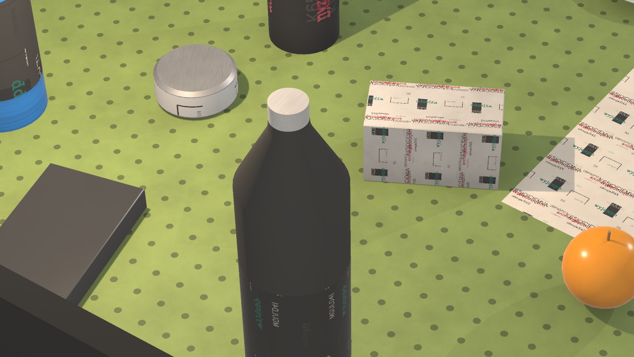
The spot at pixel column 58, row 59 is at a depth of 1654 millimeters.
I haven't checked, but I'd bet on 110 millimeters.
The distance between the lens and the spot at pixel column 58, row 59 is 1654 millimeters.
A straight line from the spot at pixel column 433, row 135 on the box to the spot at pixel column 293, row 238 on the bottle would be 347 millimeters long.
